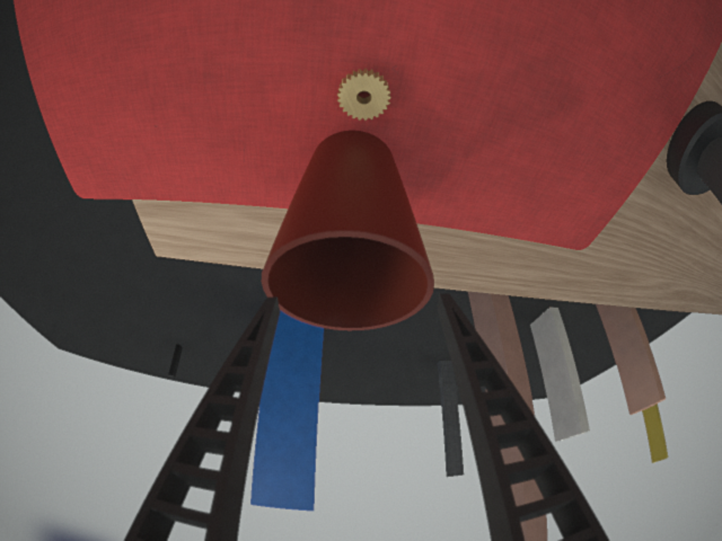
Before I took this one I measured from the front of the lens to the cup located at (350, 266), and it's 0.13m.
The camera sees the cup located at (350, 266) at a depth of 0.13m.
